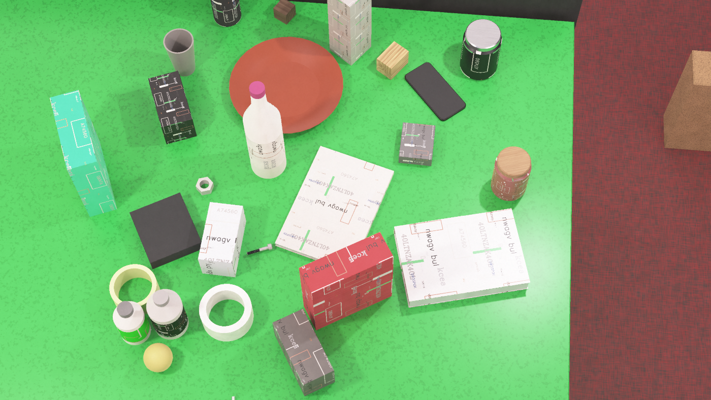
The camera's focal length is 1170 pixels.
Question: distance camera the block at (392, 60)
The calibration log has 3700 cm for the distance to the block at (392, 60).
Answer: Roughly 256 cm. The 3700 cm figure must have the wrong number or unit.

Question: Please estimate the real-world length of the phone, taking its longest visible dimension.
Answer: 14 cm.

